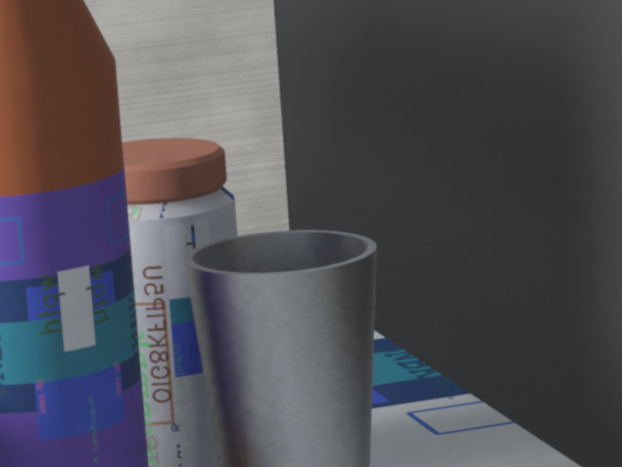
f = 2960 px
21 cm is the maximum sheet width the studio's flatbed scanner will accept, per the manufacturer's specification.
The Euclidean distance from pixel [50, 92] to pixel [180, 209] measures 14.1 cm.
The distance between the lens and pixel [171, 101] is 133.2 cm.
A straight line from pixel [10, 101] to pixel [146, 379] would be 17.8 cm long.
